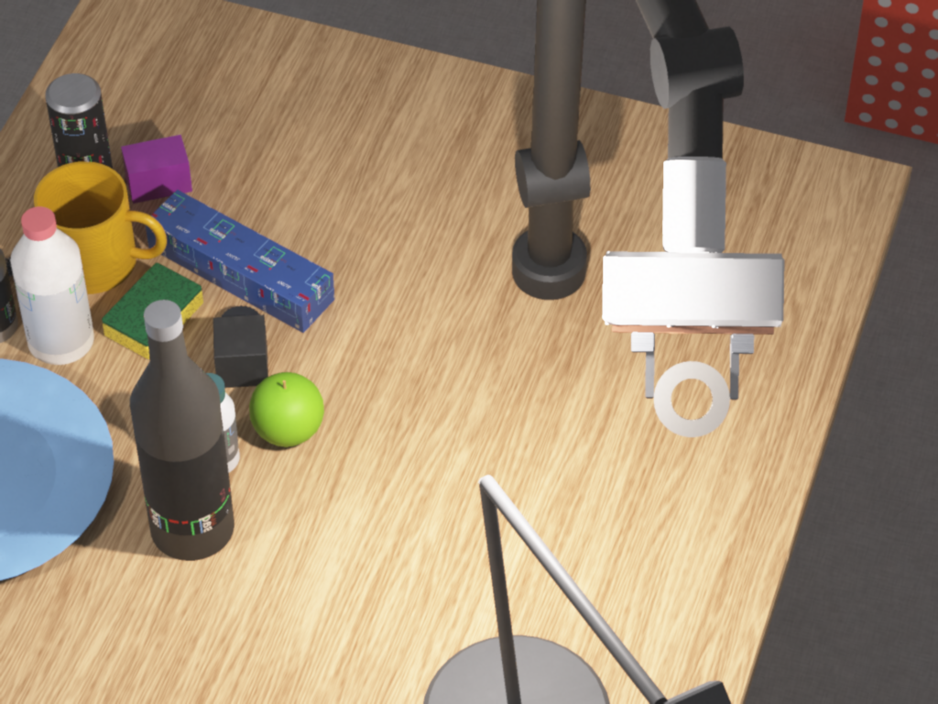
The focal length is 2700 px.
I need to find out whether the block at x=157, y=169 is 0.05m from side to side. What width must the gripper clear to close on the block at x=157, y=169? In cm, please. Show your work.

Distance from the camera ≈ 263.4 cm
Opposite edges: (126, 175), (188, 162)
Size in pixels = √((188 - 126)² + (175 - 162)²) = 63 px
True size = distance from the camera · size in pixels / focal length = 263.4 · 63 / 2700 = 6.1 cm
